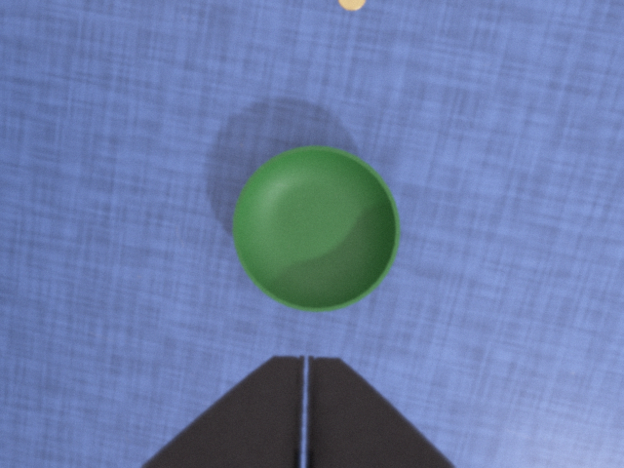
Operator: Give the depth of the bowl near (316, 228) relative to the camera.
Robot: Around 30.6 centimeters
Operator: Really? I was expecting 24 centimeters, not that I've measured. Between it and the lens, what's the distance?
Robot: Around 30.6 centimeters
